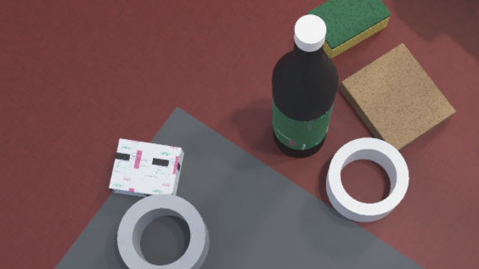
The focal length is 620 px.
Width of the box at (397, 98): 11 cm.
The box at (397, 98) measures 11 cm across.
